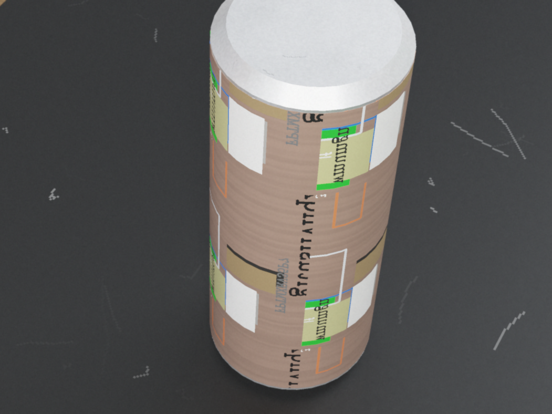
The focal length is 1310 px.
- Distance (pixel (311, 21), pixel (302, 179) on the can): 4 centimeters
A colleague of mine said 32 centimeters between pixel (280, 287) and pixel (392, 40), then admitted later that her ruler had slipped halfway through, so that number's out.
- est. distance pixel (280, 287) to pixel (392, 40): 8 centimeters
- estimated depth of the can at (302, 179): 34 centimeters
